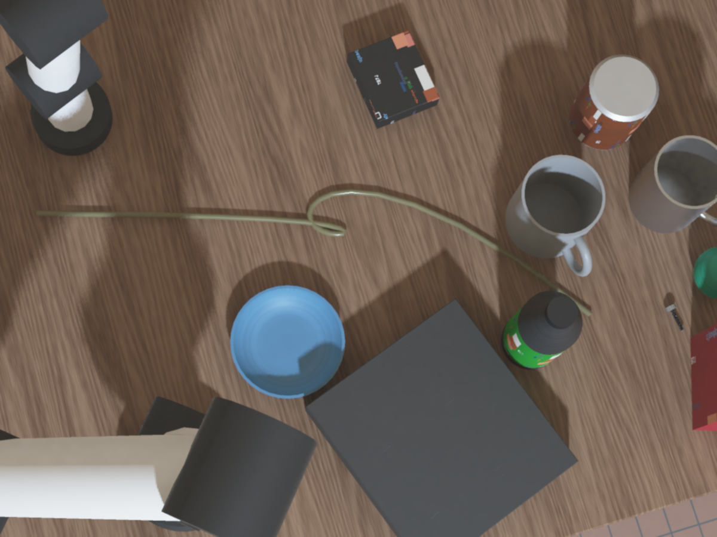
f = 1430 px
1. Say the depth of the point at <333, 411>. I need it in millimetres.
I'd say 1467 millimeters.
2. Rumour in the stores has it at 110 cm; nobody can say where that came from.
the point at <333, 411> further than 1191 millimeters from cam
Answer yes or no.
yes
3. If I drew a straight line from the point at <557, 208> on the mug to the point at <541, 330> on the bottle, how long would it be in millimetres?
Estimated: 218 millimeters.
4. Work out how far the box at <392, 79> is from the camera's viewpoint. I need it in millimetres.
About 1566 millimeters from the camera.
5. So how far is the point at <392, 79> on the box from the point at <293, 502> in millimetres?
That's roughly 470 millimeters.
